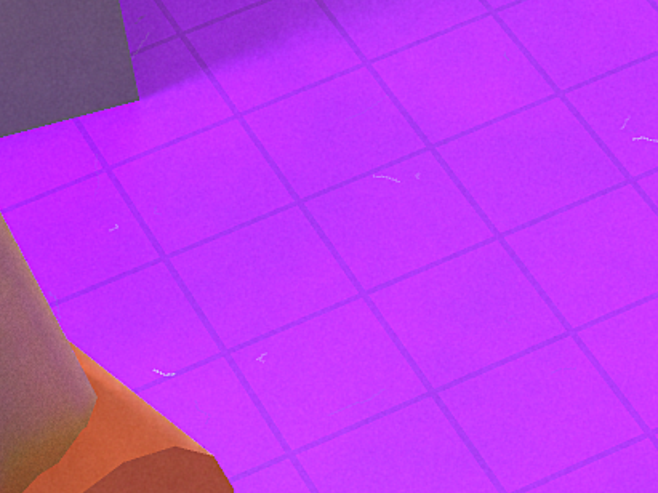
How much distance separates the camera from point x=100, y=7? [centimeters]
119.7 centimetres

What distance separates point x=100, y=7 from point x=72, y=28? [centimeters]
1.3 centimetres

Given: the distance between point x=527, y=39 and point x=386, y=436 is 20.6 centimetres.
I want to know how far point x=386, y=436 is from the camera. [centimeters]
110 centimetres

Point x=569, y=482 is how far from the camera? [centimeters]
107.7 centimetres

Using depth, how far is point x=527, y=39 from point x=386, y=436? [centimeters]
20.6 centimetres

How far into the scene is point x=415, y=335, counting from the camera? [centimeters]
113.1 centimetres

